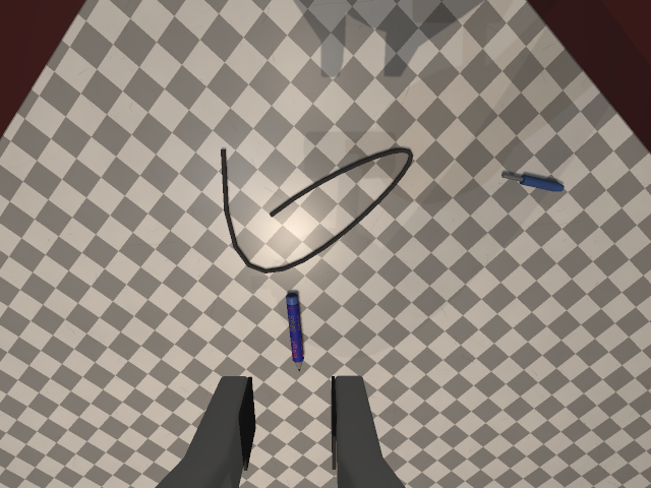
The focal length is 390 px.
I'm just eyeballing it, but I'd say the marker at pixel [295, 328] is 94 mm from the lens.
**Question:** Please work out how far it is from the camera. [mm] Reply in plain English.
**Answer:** Maybe 369 mm.

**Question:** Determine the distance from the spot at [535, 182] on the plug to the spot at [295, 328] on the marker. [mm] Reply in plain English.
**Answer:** Around 249 mm, point to point.

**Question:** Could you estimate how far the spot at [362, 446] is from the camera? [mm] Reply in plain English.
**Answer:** Approximately 91 mm.

